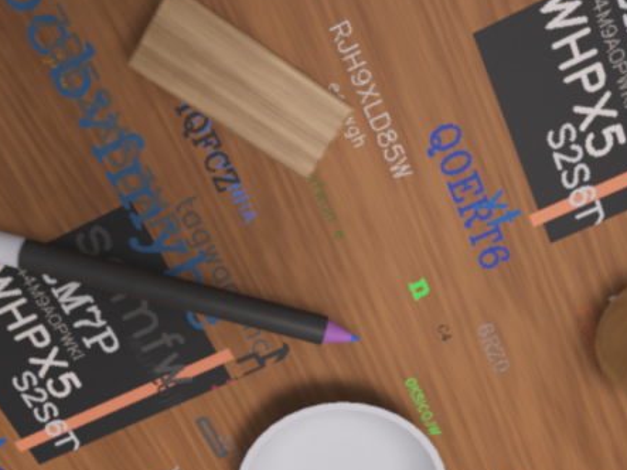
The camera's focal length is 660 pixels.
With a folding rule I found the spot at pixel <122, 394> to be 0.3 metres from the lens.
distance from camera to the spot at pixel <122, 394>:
0.3 metres
